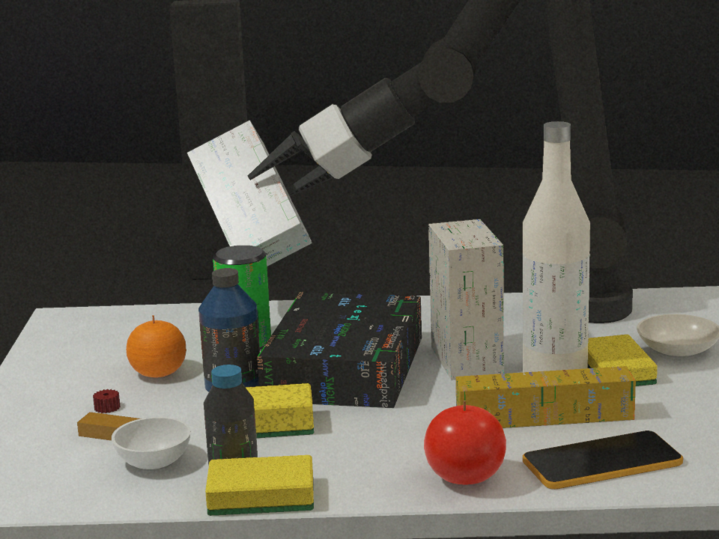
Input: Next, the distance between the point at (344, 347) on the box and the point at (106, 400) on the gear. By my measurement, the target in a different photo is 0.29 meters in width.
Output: 0.28 meters
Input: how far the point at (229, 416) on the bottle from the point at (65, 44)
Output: 3.87 meters
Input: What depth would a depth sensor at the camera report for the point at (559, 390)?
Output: 1.53 meters
